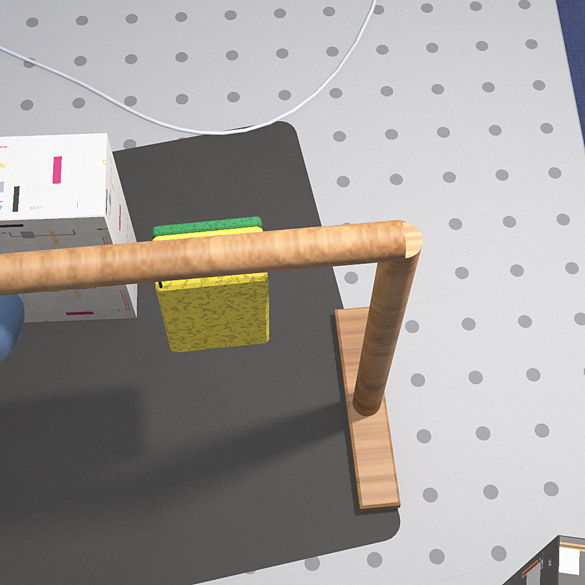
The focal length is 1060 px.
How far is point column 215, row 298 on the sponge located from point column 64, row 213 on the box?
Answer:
Approximately 0.149 m
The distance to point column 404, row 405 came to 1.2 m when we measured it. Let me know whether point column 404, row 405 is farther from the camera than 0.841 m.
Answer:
Yep
